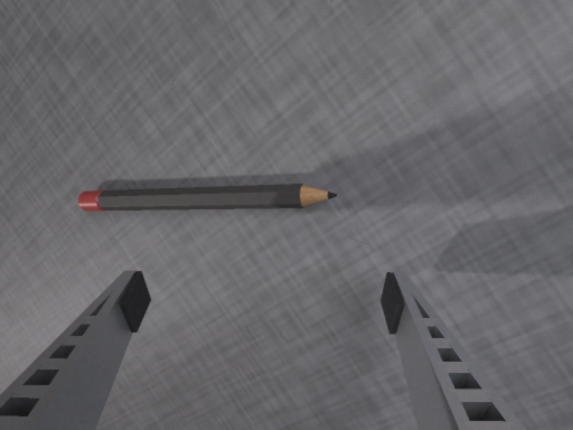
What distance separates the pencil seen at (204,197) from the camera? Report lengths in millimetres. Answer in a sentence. The depth is 154 mm.
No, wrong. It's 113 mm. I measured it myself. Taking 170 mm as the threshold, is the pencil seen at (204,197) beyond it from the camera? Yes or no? no
